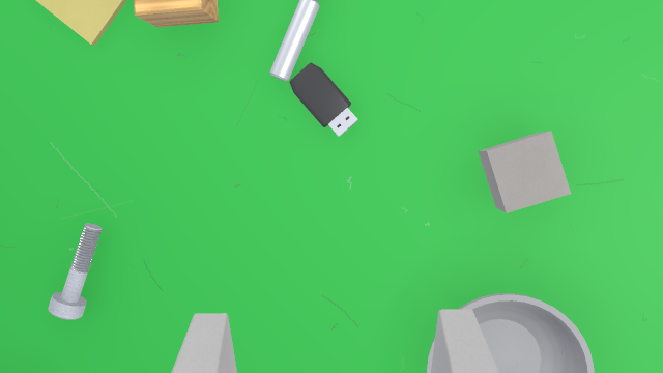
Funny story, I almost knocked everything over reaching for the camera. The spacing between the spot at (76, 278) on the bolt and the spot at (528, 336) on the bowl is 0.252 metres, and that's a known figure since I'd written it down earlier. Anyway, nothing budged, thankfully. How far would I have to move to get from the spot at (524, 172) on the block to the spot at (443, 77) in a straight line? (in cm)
7 centimeters
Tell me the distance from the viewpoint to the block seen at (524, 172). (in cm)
29.7 centimeters
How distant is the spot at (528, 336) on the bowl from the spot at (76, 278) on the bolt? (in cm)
25.2 centimeters
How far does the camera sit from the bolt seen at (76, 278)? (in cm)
34.3 centimeters
